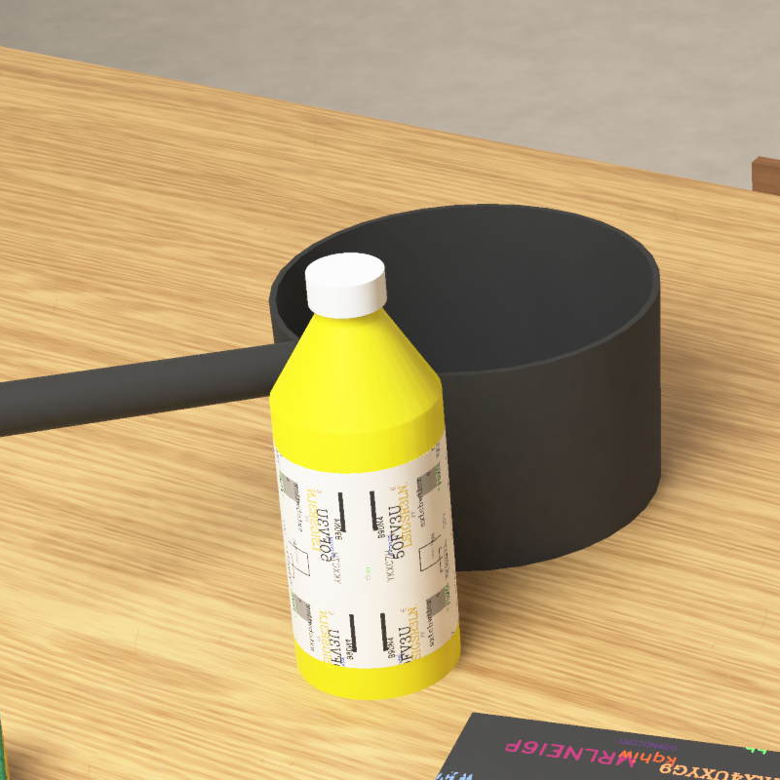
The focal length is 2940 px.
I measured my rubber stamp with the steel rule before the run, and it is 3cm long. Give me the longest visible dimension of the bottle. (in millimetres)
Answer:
around 180 millimetres
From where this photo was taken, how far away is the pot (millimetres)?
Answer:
Maybe 1370 millimetres.
